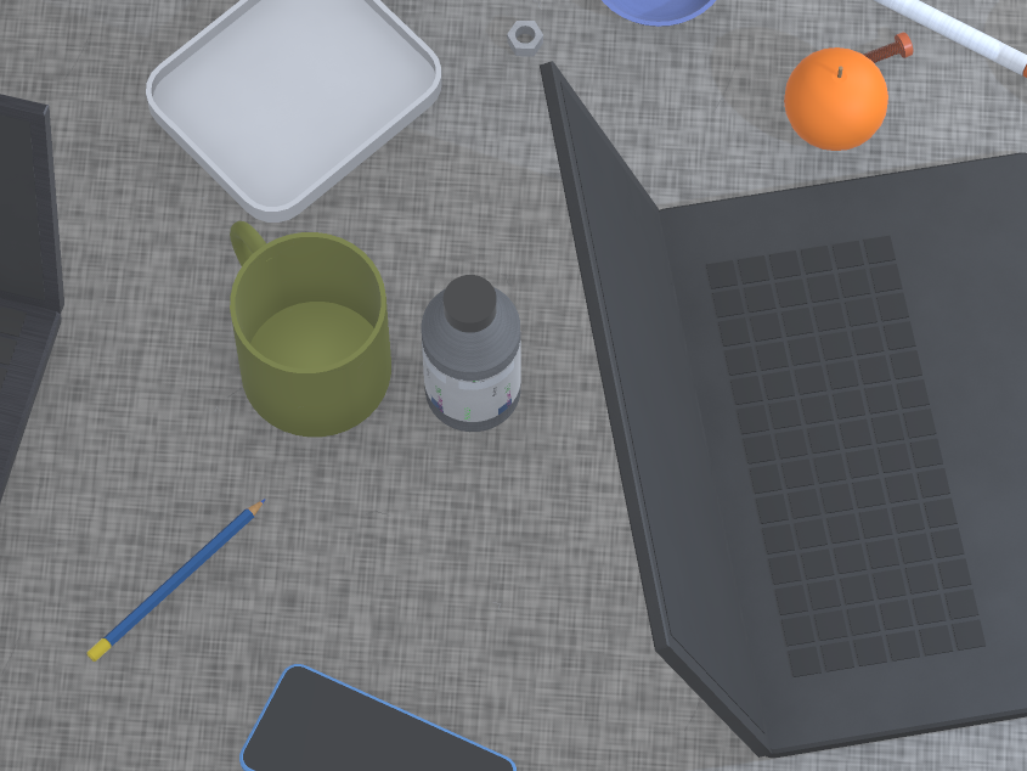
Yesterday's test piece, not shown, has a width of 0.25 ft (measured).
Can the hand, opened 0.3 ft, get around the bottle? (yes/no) Yes
